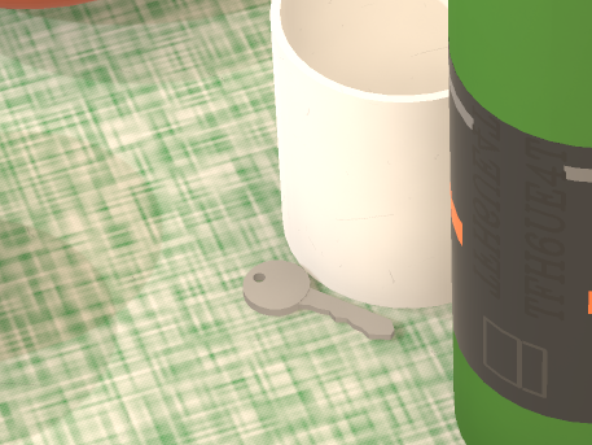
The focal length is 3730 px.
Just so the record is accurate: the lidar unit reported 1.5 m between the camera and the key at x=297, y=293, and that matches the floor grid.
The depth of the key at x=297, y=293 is 1.5 m.
